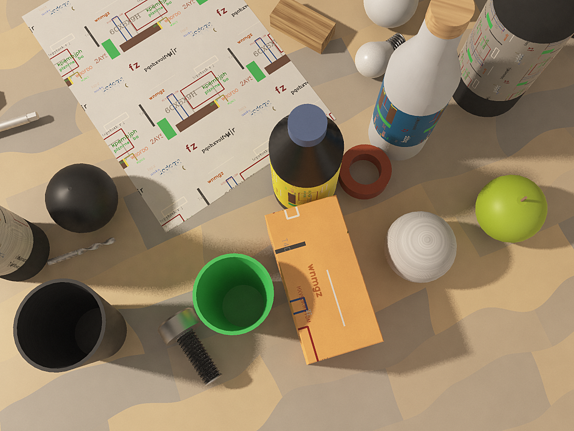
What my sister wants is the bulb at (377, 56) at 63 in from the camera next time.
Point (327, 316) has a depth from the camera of 21 in.
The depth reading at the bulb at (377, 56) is 24 in.
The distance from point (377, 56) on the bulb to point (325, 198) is 7 in.
